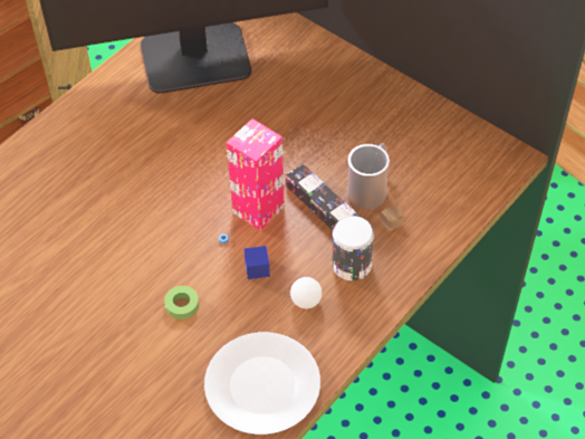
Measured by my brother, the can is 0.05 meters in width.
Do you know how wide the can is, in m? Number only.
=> 0.05
